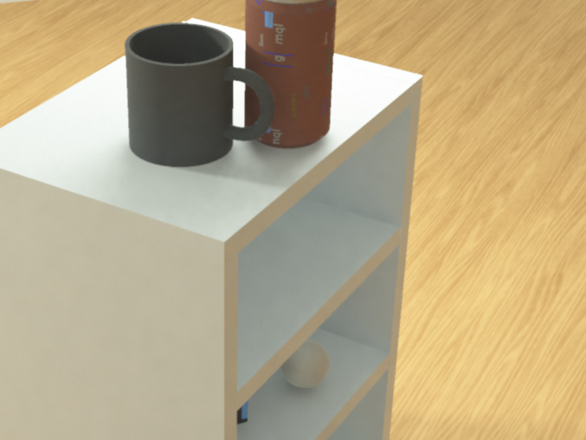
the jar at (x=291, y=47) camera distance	0.907 m.
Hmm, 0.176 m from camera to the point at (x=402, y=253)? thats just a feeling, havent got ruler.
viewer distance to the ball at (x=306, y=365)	1.119 m.
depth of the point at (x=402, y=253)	1.148 m.
